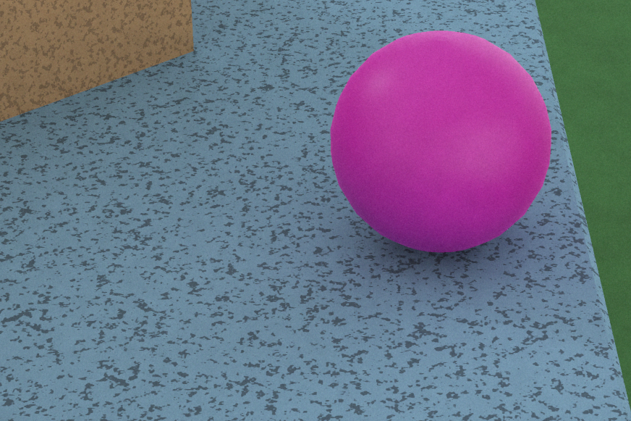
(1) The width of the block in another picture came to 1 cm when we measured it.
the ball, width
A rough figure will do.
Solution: 6 cm
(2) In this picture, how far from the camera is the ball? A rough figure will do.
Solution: 44 cm
